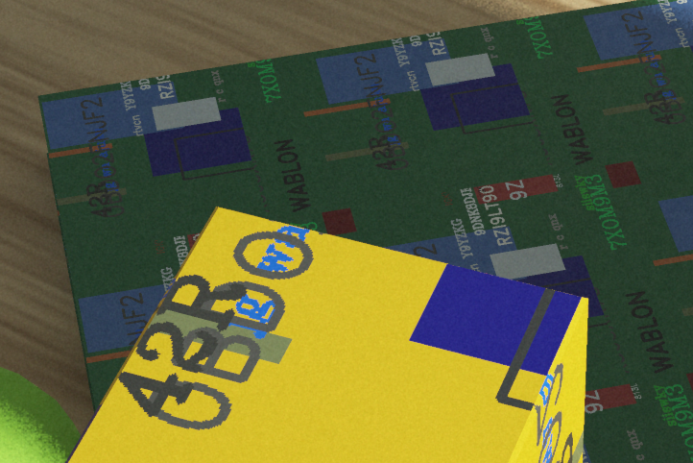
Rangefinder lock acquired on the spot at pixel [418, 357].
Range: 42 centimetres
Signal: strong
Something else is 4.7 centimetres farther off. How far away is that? 46.7 centimetres
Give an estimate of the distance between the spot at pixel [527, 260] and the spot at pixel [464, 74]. 7.1 centimetres
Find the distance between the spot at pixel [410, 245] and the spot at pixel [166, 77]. 9.2 centimetres
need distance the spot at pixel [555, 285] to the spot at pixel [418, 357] 27.1 centimetres
